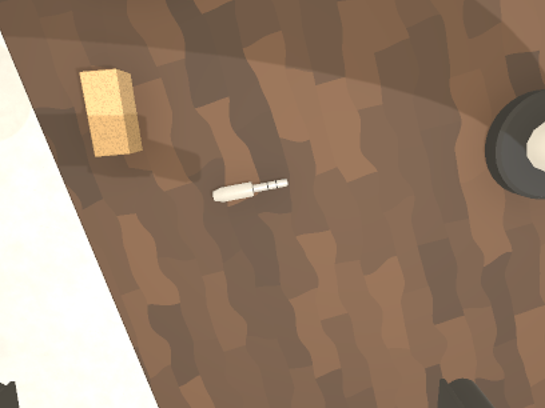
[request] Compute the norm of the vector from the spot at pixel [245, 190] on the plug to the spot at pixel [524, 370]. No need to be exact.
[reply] 33 centimeters
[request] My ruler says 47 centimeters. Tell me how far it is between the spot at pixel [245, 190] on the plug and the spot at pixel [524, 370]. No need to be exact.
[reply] 47 centimeters
